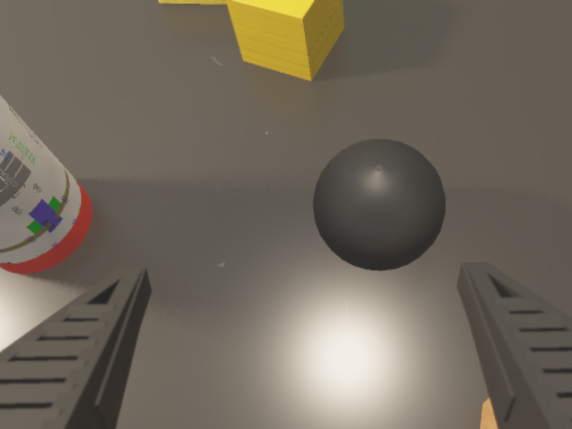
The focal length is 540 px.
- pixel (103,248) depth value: 12.6 in
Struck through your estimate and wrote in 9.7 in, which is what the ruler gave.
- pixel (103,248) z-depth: 9.7 in
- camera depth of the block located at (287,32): 10 in
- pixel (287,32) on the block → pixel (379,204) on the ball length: 4.5 in
